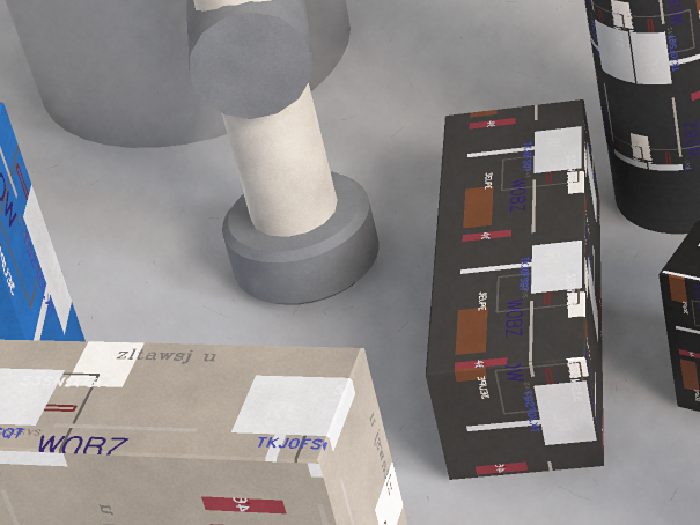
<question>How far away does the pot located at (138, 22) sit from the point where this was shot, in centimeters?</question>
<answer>127cm</answer>
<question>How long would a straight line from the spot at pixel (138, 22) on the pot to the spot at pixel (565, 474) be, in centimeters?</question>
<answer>38.9cm</answer>
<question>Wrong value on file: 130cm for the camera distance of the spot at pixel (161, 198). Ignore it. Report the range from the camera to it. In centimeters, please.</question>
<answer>128.2cm</answer>
